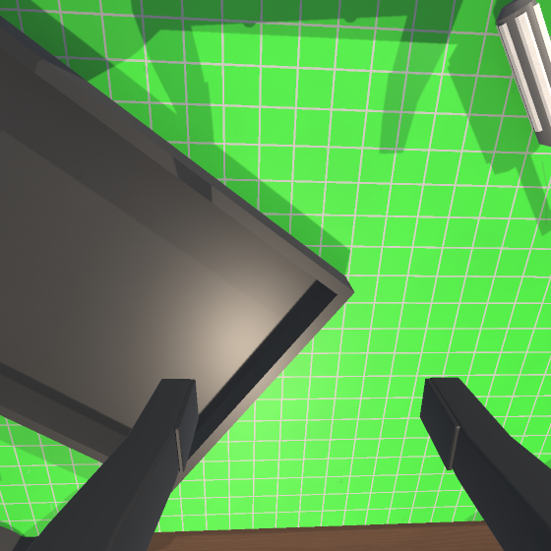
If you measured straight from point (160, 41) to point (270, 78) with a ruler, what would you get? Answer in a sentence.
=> I'd say 47 mm.
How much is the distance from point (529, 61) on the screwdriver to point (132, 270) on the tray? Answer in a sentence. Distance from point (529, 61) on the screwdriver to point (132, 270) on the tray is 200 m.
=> It looks closer to 197 mm, so I'd double-check that 200 m.
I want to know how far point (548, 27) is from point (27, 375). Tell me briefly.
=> Roughly 302 mm.
